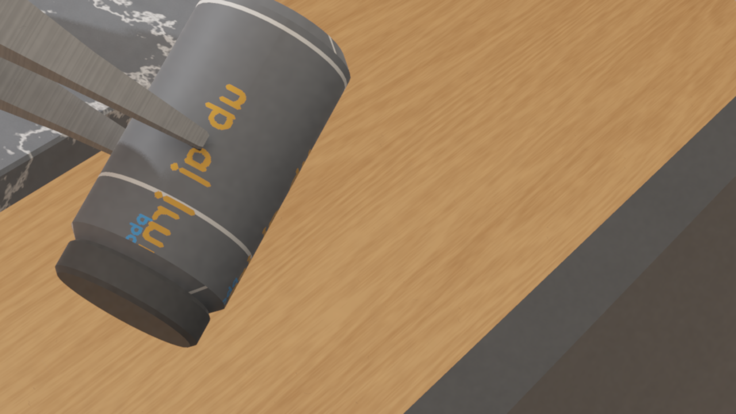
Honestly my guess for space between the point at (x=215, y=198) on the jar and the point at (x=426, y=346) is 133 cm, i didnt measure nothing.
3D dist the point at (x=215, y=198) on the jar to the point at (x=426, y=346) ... 183 cm
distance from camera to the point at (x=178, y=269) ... 84 cm
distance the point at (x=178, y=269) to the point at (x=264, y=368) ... 171 cm
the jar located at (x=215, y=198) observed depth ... 84 cm
